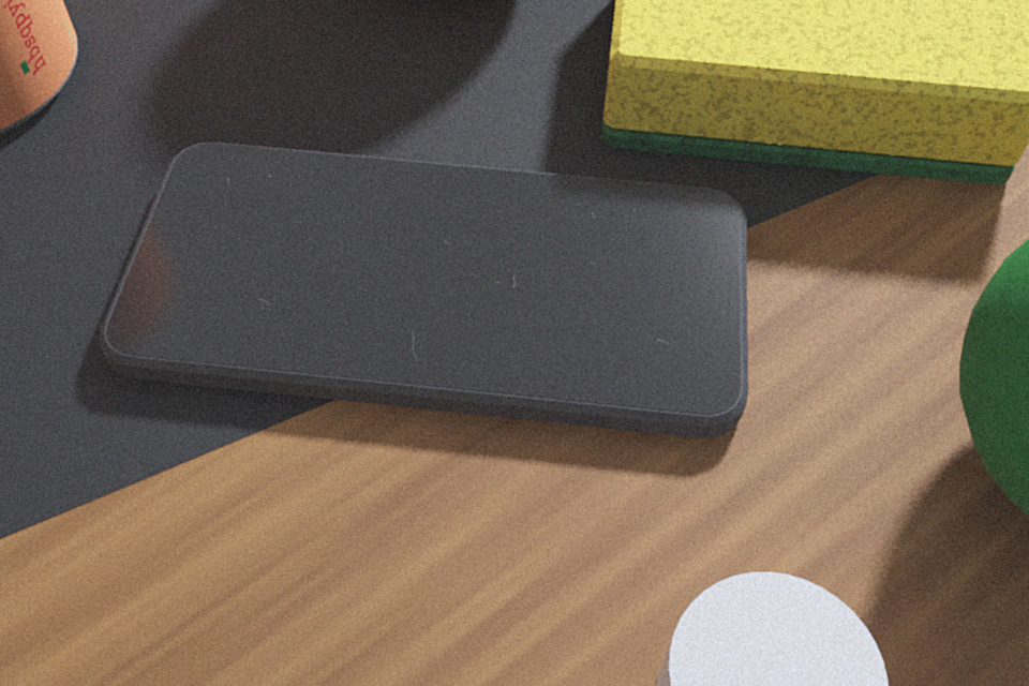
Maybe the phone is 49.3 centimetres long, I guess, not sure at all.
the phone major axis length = 14.3 centimetres
